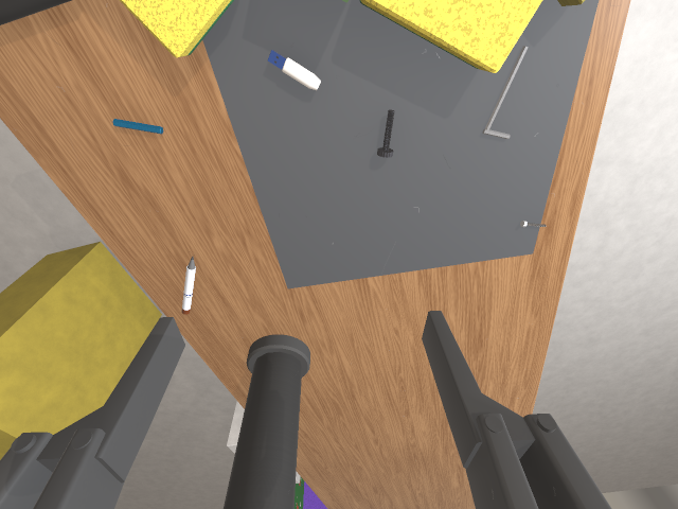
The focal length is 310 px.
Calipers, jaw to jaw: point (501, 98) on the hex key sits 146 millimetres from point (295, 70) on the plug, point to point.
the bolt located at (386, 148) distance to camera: 236 millimetres
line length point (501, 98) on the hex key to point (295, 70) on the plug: 146 millimetres
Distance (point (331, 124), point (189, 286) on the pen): 207 millimetres
